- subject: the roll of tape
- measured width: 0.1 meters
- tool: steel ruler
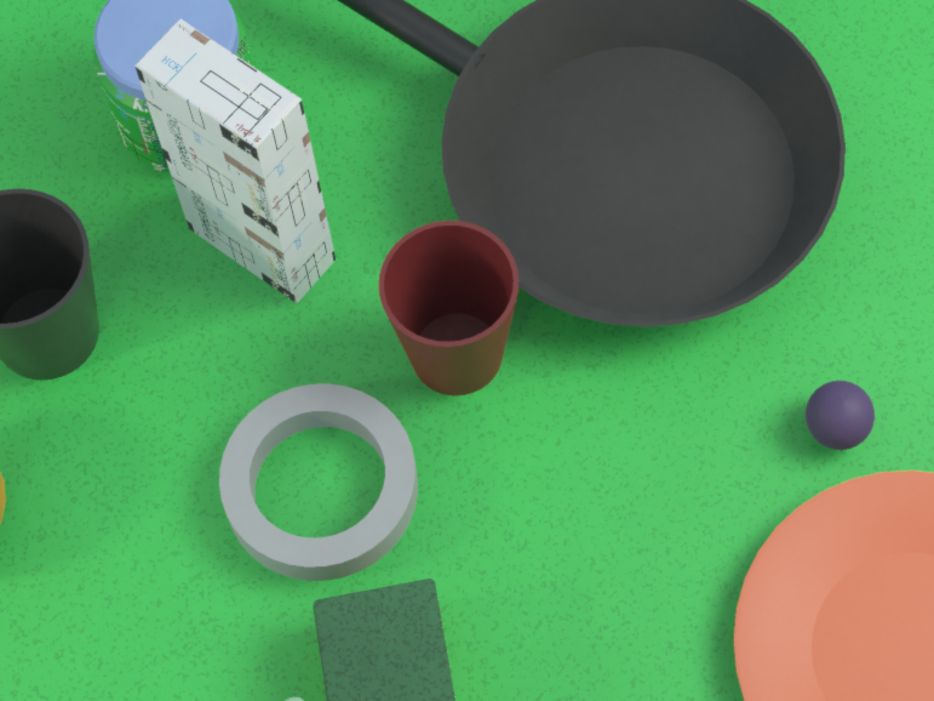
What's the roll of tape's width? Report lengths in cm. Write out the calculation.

Actual size ≈ 10.0 cm (your figure)
There's nothing to calculate: the width is 10.0 cm.
